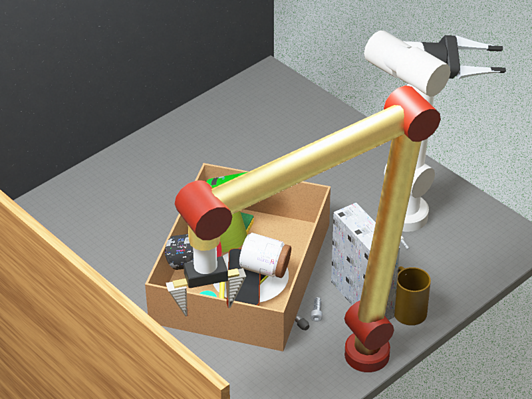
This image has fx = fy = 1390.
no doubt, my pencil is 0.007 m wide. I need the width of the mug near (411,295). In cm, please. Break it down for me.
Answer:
Depth ~ 292.3 cm
Edge pixels: (396, 295), (428, 297)
Apparent size = sqrt((428 - 396)**2 + (297 - 295)**2) = 32 px
Real size = depth * apparent size / focal length = 292.3 * 32 / 1390 = 6.7 cm
